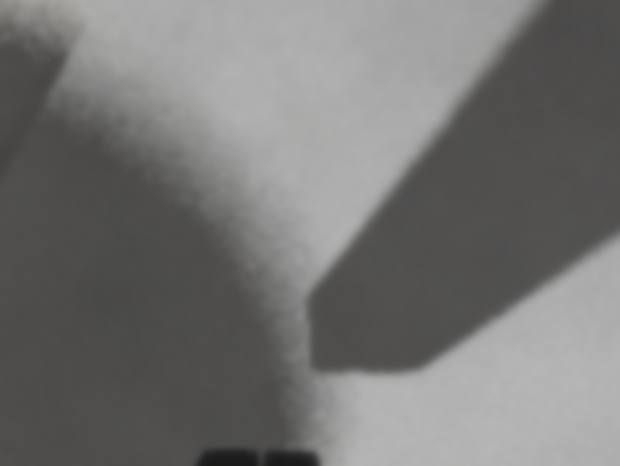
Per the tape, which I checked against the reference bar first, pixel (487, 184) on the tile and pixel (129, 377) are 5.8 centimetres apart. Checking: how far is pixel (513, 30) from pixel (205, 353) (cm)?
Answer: ~6.2 cm.
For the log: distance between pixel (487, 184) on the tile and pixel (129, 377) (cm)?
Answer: 5.8 cm.
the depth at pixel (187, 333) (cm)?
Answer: ~14.6 cm.
